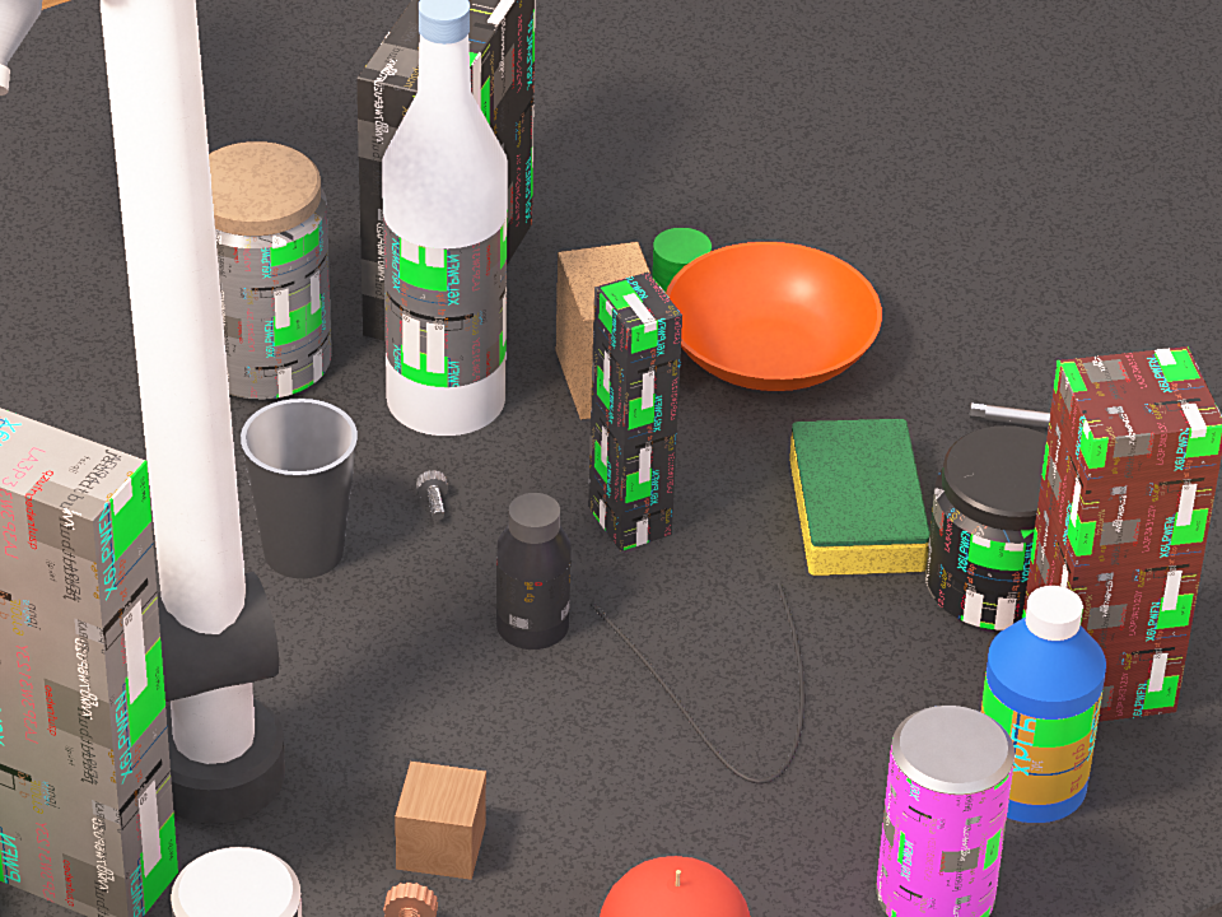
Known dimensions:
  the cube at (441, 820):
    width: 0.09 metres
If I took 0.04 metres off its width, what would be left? 0.05 metres
